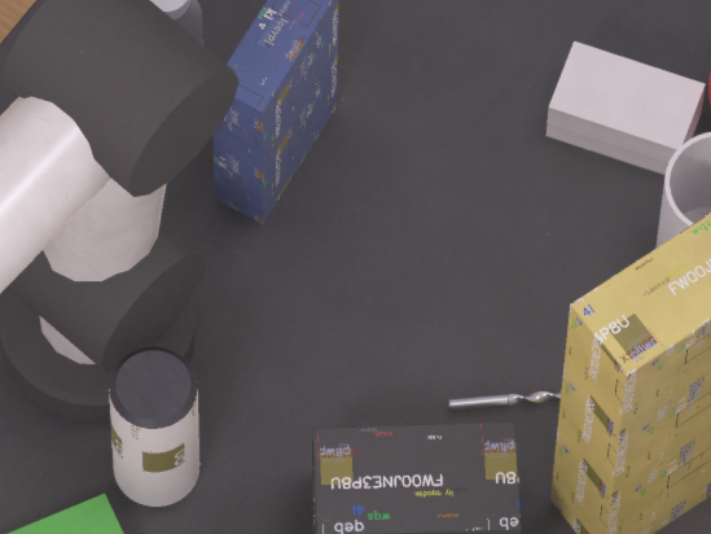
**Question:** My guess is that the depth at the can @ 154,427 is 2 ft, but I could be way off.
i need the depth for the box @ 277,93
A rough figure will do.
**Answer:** 13 ft

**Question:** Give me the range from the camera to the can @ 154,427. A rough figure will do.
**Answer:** 13 ft

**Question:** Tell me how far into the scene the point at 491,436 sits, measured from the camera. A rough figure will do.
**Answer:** 13 ft

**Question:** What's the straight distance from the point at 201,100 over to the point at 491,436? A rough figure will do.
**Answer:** 1 ft

